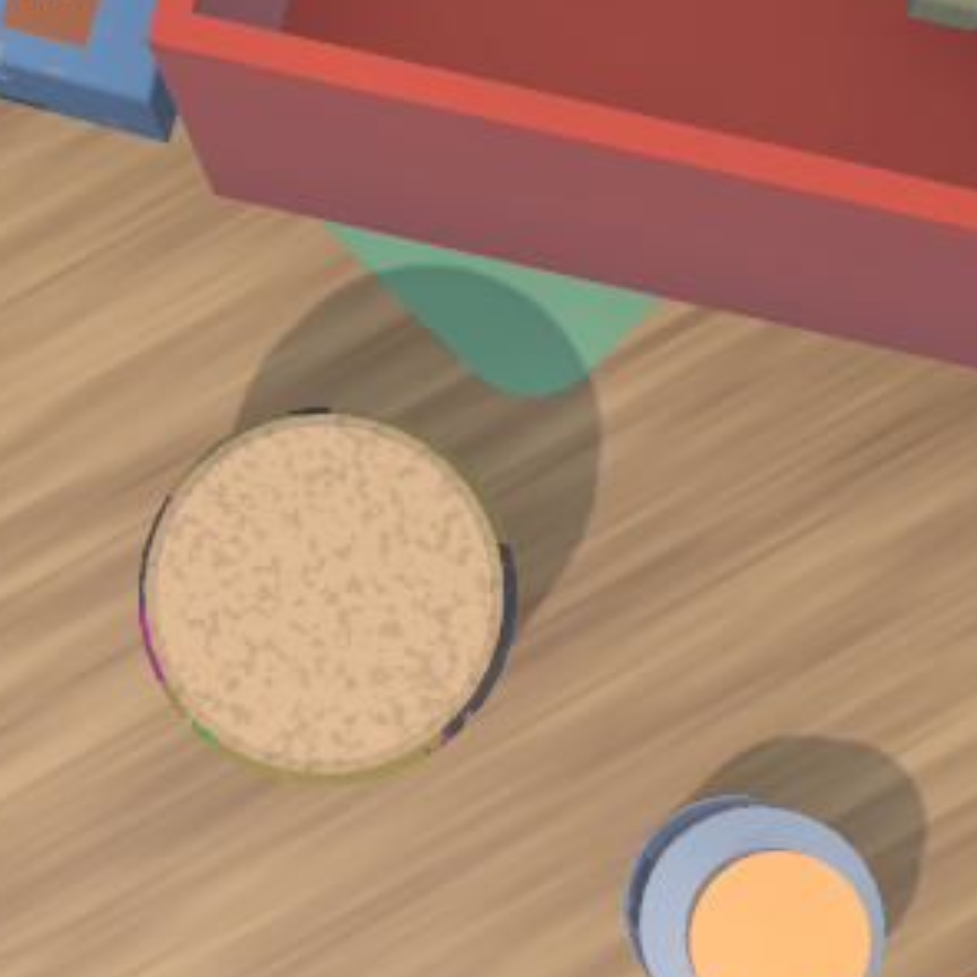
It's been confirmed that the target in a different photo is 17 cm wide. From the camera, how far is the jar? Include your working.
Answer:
Physical size ≈ 5.8 cm
Edge pixels: (140, 596), (514, 596)
Size in the image = 514 − 140 = 374 px
Focal length ≈ 3610 px
Depth = focal length × physical size / size in the image = 3610 × 5.8 / 374 = 56.0 cm
